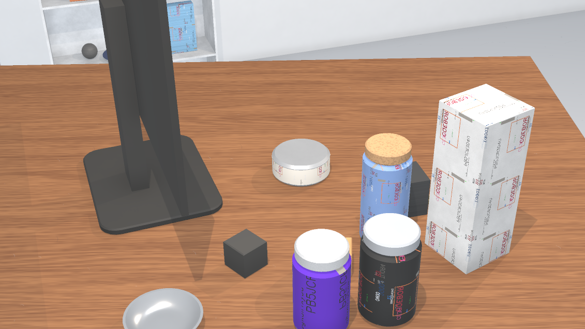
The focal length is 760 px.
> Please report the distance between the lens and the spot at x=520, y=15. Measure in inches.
145.6 in
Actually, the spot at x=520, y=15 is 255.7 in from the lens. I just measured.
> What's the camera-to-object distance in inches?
255.7 in
